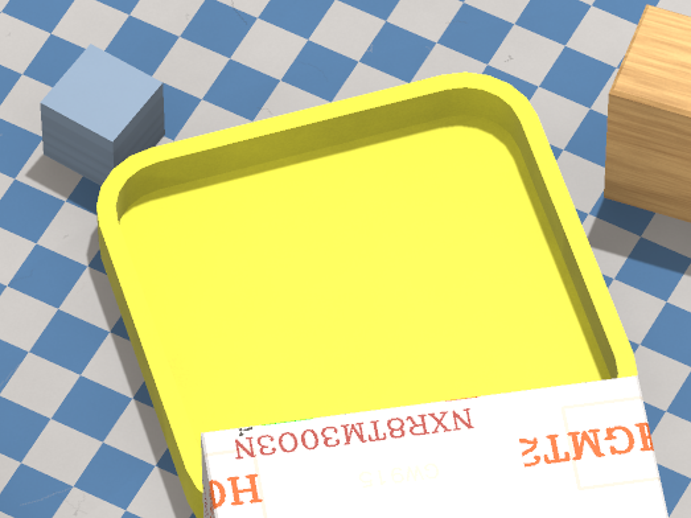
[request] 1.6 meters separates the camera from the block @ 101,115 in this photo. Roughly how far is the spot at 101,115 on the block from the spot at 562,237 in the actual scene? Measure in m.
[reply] 0.11 meters
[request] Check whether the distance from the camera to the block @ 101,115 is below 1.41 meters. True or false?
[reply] False
